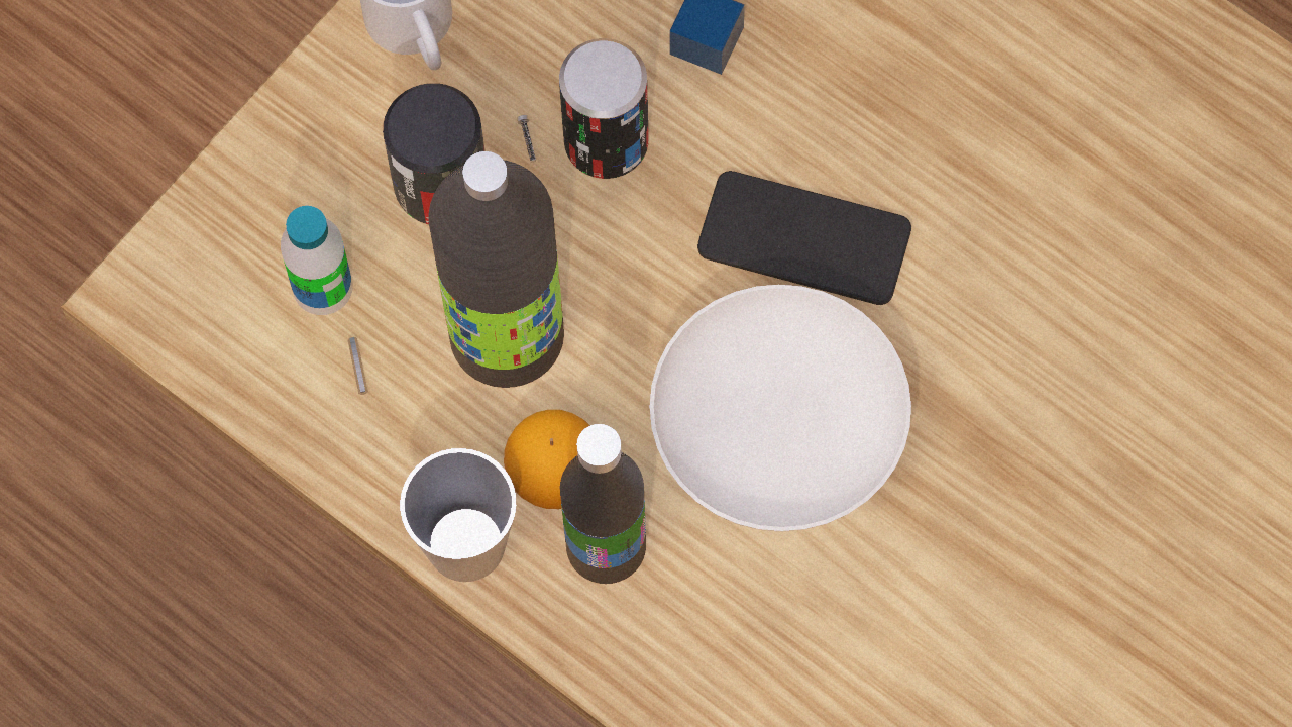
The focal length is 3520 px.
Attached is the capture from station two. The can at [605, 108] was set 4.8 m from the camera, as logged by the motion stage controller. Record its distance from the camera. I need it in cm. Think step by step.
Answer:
Distance ~ 480.0 cm (given)
No estimate is needed, so the answer is 480.0 cm.
